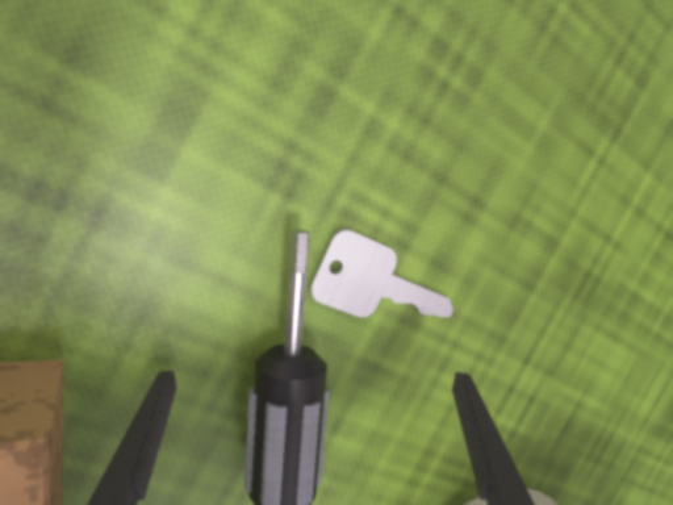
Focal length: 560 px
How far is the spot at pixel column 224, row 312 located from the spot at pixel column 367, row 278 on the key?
about 3.9 centimetres
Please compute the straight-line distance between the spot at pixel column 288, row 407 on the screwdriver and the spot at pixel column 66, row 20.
about 9.8 centimetres
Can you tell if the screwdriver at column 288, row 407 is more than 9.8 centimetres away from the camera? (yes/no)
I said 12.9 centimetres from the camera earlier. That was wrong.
yes
